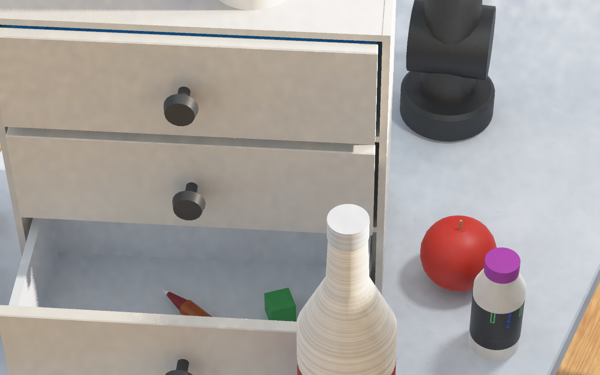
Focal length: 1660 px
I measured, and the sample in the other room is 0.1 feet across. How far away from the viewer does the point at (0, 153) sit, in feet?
5.4 feet
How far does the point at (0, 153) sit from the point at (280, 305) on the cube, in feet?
1.2 feet
